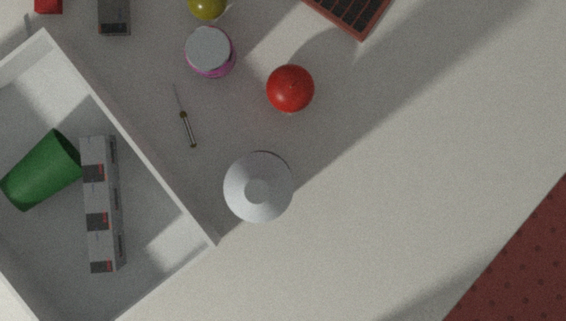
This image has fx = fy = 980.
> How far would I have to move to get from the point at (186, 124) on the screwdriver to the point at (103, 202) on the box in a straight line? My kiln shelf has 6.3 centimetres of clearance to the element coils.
It comes to 17.5 centimetres.
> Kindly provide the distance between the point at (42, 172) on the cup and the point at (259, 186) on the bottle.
roughly 38.7 centimetres
